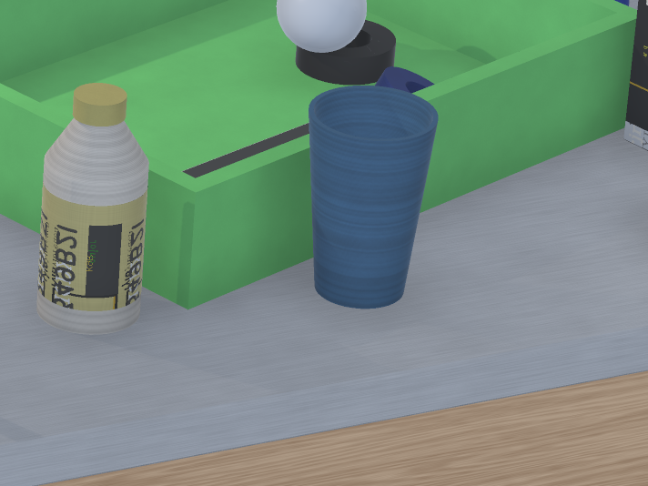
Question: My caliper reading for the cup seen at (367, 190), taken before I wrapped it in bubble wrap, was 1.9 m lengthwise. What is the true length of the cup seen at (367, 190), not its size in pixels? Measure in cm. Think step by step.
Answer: 1.9 m can't be right, so I'll go by the picture.
Distance from the camera ~ 279.1 cm
Opposite edges: (373, 86), (373, 308)
Span in pixels = 308 - 86 = 222 px
Focal length ~ 4840 px
Actual span = distance from the camera * span in pixels / focal length = 279.1 * 222 / 4840 = 12.8 cm
